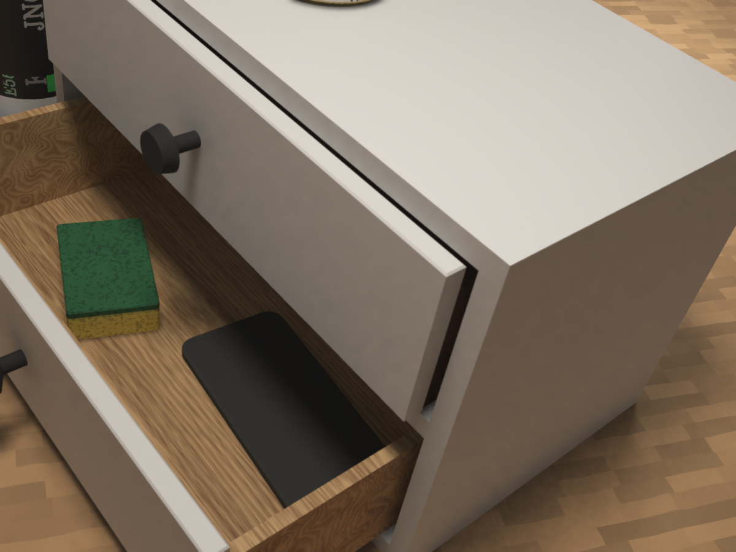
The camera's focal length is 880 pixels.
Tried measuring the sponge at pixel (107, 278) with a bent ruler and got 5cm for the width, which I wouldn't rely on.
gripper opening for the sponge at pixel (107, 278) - 6cm.
